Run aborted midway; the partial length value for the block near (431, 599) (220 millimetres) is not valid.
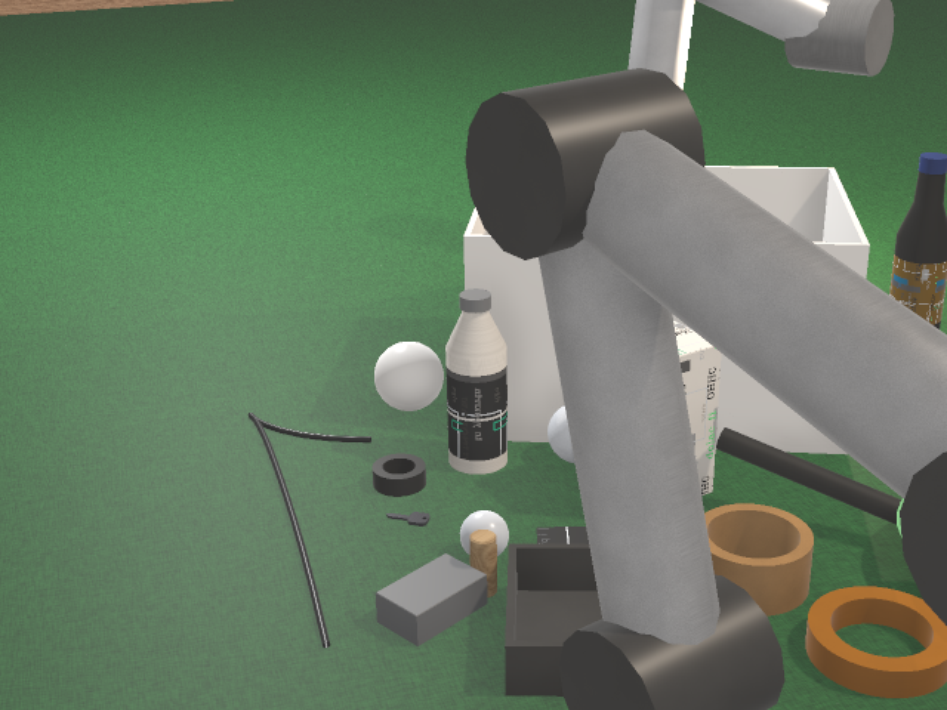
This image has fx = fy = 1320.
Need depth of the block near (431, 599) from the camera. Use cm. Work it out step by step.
Physical span ≈ 8.9 cm
Edges: (385, 626), (480, 571)
Span in pixels = √((480 − 385)² + (626 − 571)²) = 110 px
Depth = focal length × physical span / span in pixels = 1320 × 8.9 / 110 = 106.8 cm
